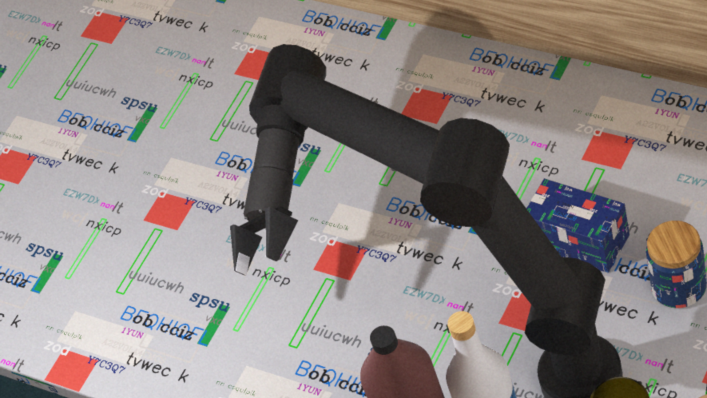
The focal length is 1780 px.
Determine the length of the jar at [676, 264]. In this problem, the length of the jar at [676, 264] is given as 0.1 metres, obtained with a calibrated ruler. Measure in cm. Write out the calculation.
Actual span ≈ 10.0 cm (given)
Answer: 10.0 cm
